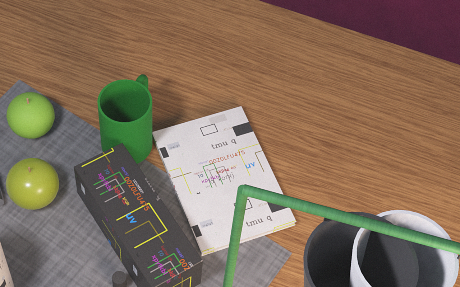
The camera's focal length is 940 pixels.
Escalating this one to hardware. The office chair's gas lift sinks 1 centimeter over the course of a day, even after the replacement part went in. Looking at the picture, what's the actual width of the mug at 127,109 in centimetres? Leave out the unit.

6.8

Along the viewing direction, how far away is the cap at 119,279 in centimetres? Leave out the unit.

117.1

